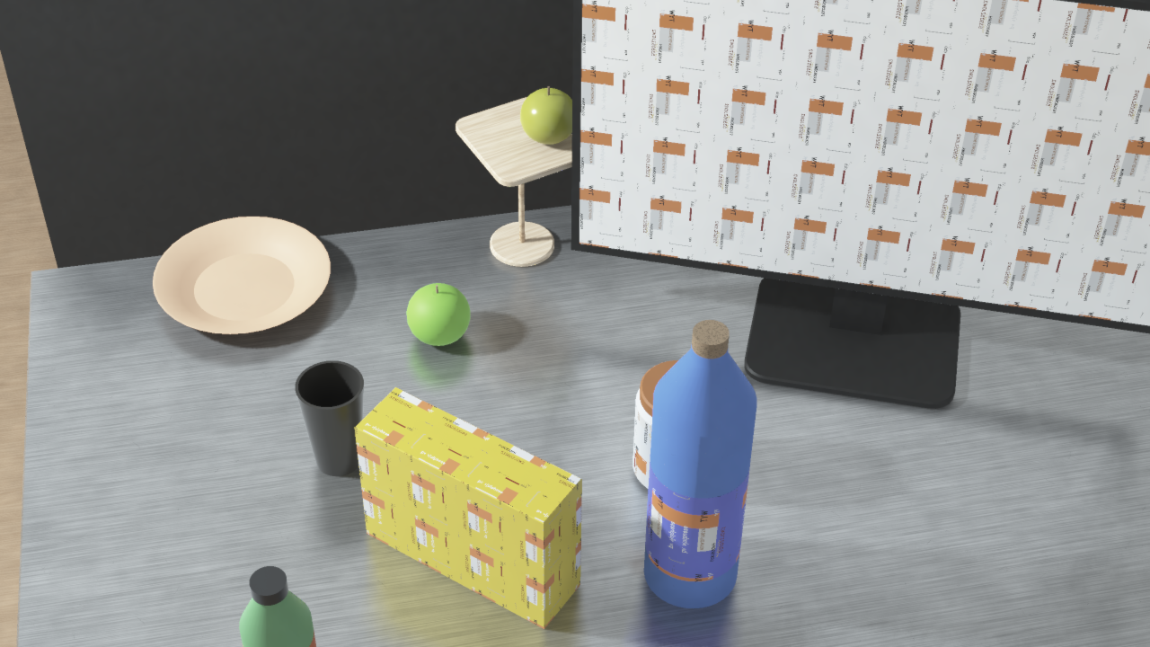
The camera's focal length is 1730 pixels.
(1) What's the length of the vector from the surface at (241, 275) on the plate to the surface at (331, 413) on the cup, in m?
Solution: 0.34 meters
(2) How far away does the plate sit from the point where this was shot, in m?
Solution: 1.92 meters
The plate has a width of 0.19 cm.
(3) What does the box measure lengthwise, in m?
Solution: 0.23 meters
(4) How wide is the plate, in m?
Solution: It looks closer to 0.19 meters, so I'd double-check that 0.19 cm.
